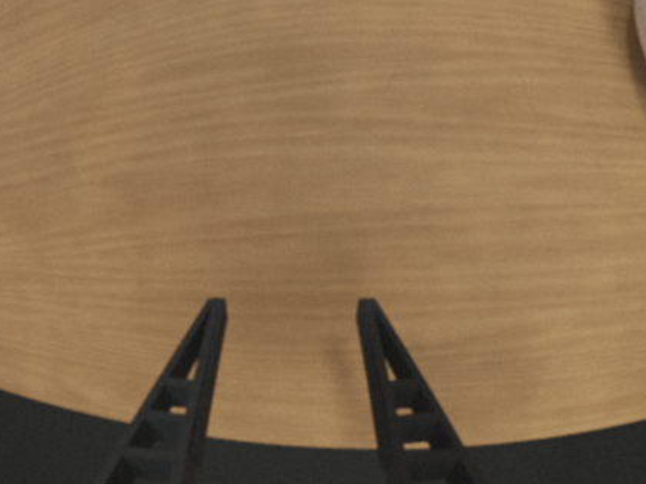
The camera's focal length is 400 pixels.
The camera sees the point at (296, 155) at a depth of 0.167 m.
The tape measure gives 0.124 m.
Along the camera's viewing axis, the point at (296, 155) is 0.124 m out.
